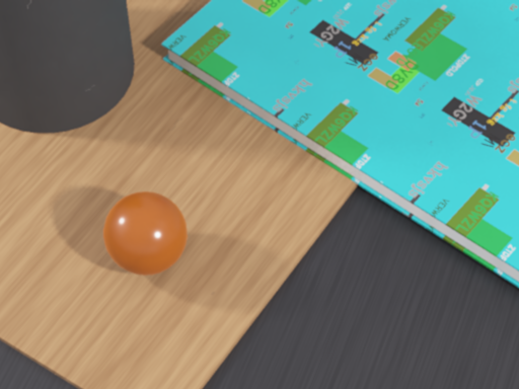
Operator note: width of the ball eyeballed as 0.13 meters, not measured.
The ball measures 0.03 meters across.
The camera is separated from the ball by 0.47 meters.
